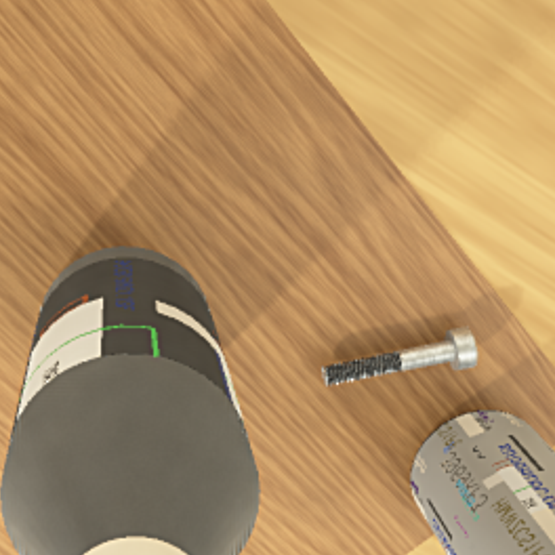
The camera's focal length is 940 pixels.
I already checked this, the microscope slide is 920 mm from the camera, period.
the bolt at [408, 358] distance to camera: 346 mm
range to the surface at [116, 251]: 322 mm
